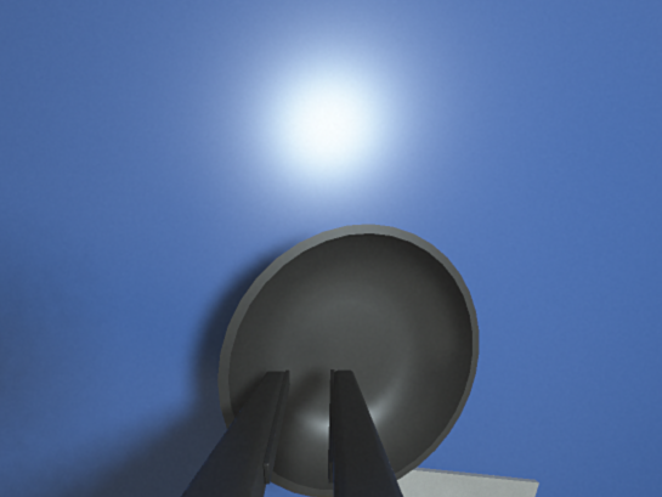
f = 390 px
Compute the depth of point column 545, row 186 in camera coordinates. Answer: Roughly 0.177 meters.
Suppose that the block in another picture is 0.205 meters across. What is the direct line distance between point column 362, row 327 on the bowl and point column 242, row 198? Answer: approx 0.066 meters
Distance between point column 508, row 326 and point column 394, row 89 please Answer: The distance is about 0.117 meters.
